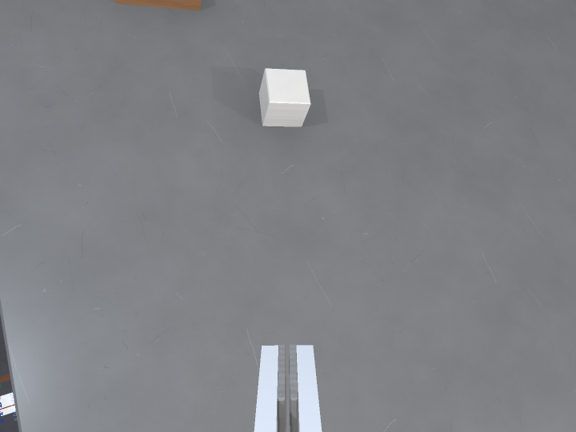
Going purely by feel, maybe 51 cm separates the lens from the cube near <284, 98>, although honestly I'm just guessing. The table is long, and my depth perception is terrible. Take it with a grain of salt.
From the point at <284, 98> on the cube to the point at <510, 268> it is 24.3 cm.
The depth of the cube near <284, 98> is 42.7 cm.
